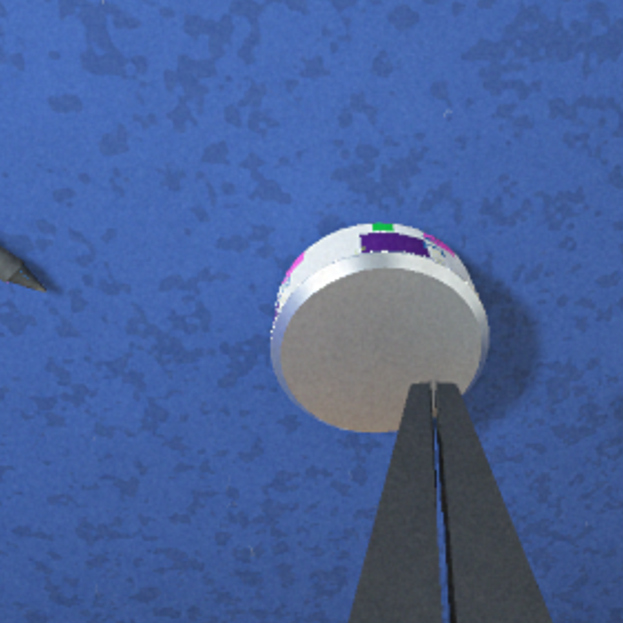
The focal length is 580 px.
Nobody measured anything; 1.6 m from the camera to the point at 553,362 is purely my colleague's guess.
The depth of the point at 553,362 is 0.26 m.
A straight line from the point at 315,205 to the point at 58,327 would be 0.12 m long.
